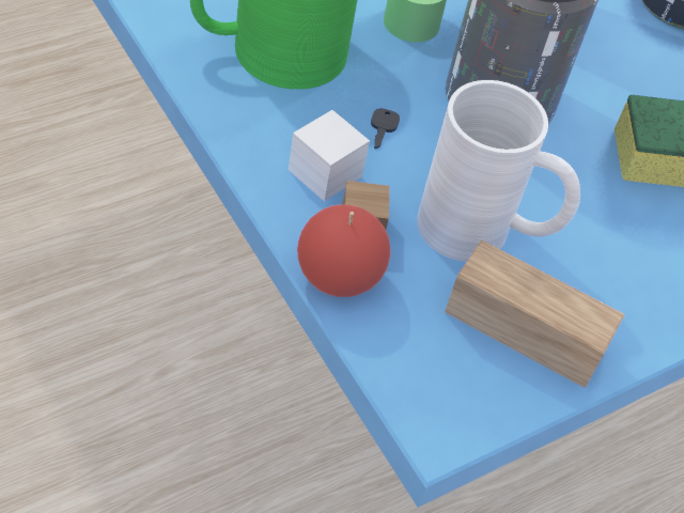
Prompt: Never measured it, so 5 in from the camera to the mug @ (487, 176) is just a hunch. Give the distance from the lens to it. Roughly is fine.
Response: 29 in

